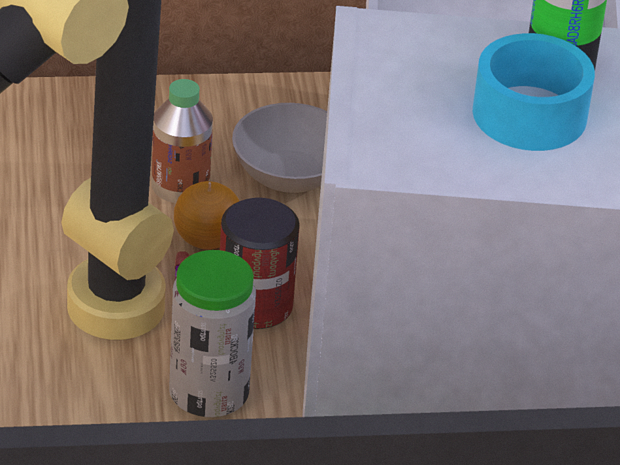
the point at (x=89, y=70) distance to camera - 2.85 m
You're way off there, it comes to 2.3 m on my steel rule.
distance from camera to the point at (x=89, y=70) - 2.3 m
